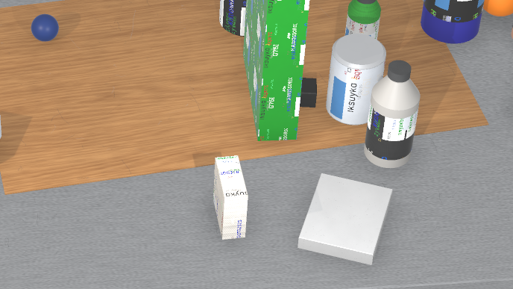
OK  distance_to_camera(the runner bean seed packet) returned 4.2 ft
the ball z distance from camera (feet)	7.6
